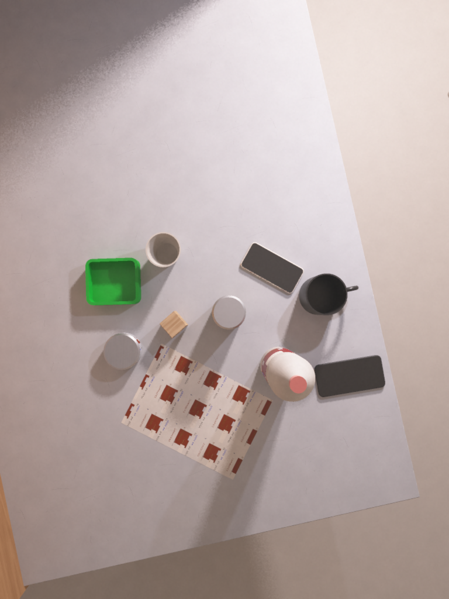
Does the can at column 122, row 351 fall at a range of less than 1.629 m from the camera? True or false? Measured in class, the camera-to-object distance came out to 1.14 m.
true
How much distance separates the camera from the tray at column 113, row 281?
roughly 1.176 m
